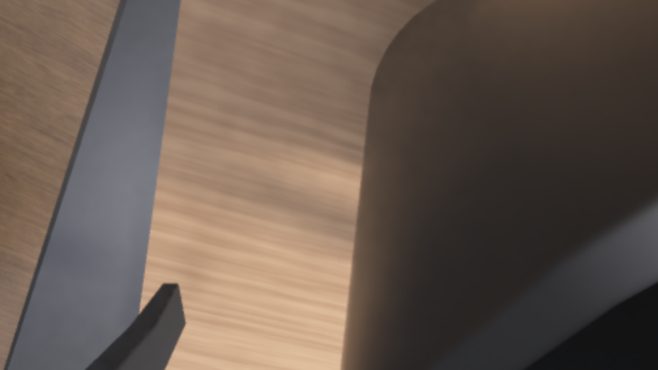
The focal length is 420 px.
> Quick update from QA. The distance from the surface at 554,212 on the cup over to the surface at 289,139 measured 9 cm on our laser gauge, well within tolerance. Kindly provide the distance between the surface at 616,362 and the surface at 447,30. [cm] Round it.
6 cm.
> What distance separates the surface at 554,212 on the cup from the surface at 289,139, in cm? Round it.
9 cm.
